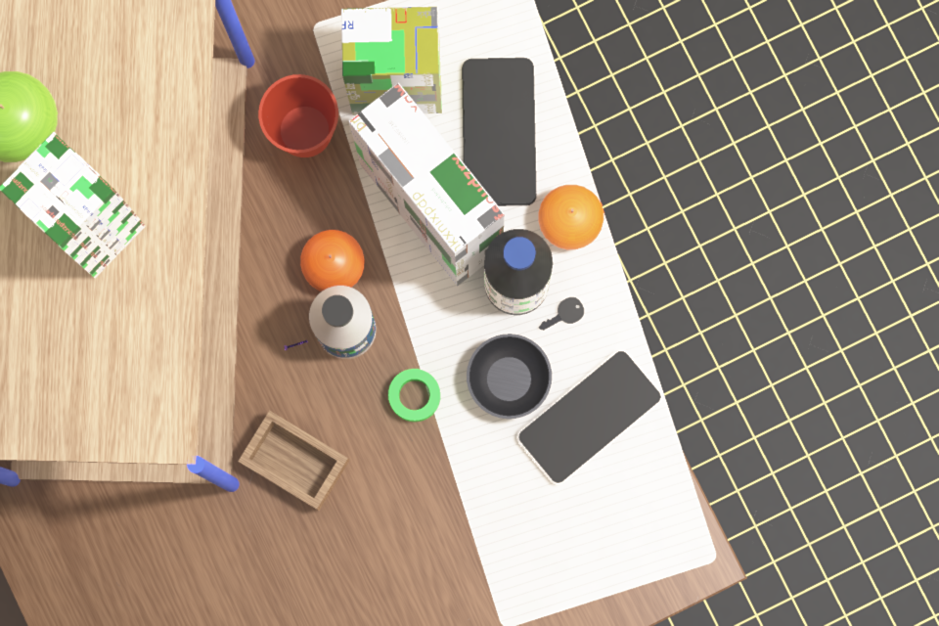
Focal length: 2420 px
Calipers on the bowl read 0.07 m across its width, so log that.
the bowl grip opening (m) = 0.07
